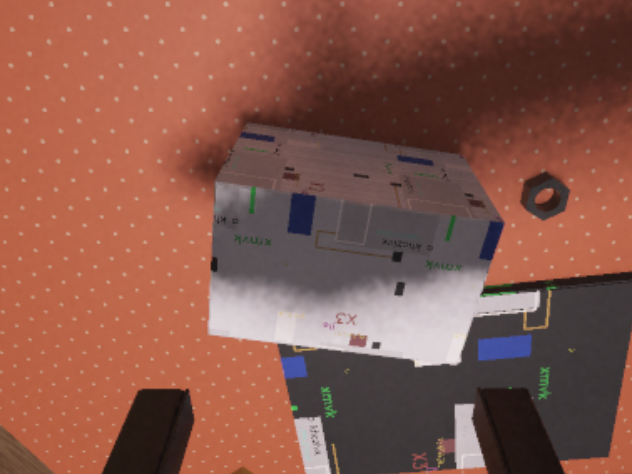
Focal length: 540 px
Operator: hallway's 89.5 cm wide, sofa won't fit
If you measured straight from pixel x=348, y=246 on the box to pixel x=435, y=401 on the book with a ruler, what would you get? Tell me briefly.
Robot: 16.7 cm or so.
